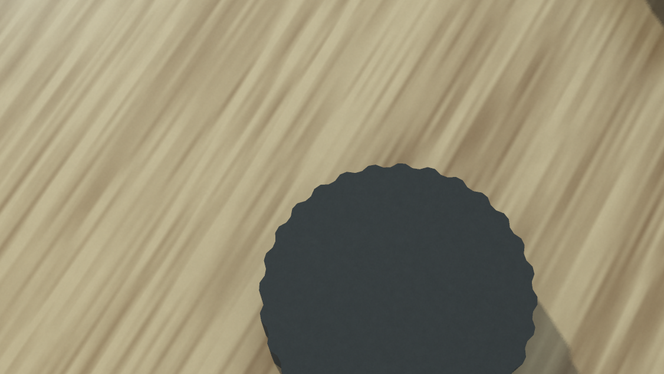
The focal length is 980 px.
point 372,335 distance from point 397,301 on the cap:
0.9 cm
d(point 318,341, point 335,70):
7.1 cm
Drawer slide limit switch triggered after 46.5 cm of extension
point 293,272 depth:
20.3 cm
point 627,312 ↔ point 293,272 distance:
7.5 cm
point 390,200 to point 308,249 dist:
2 cm
